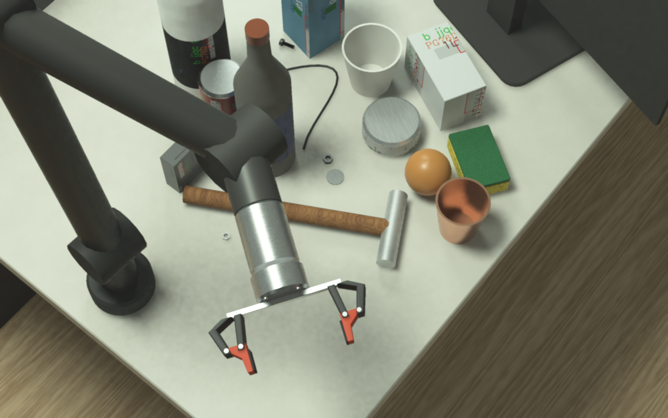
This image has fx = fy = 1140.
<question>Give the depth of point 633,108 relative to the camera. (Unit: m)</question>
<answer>2.5m</answer>
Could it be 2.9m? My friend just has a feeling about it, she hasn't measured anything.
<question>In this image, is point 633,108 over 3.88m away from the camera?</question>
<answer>no</answer>
